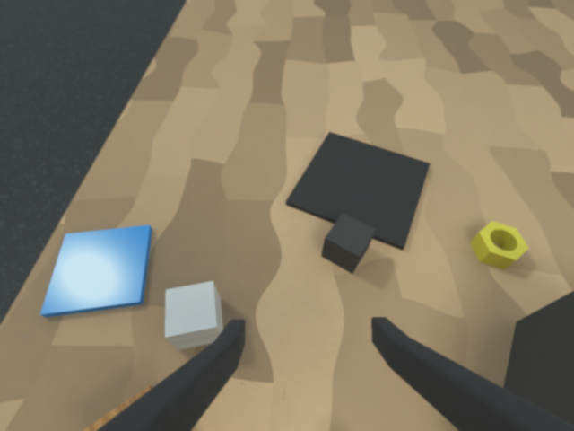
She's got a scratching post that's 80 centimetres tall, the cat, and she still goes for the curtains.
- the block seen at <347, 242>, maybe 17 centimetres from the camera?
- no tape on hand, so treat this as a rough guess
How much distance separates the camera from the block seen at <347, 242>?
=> That's 23.6 centimetres.
